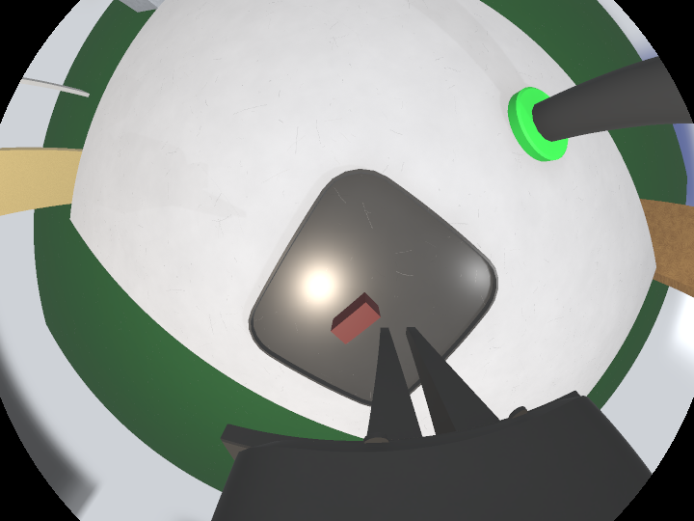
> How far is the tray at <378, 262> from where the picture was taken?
Approx. 8.6 in.
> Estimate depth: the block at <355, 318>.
Approx. 8.1 in.
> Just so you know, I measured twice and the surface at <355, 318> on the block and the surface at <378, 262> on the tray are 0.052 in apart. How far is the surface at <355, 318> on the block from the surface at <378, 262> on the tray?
0.052 in can't be right. It looks like about 2.2 in.
